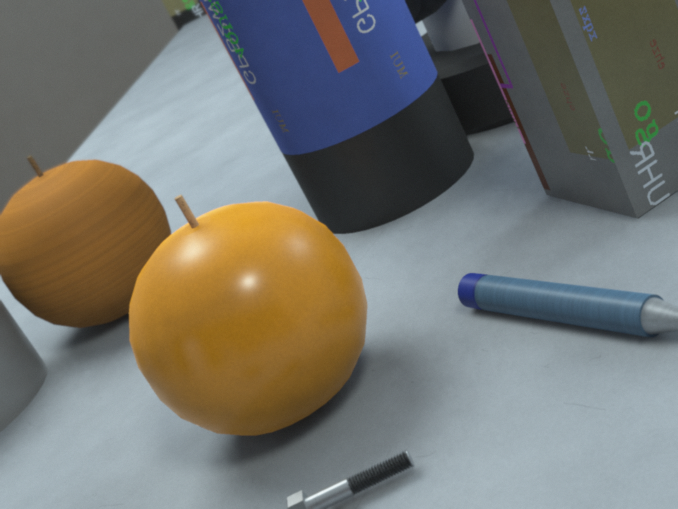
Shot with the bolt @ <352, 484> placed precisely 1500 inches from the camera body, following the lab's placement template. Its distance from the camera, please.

That 1500 inches doesn't fit this picture. I'd estimate 10 inches.

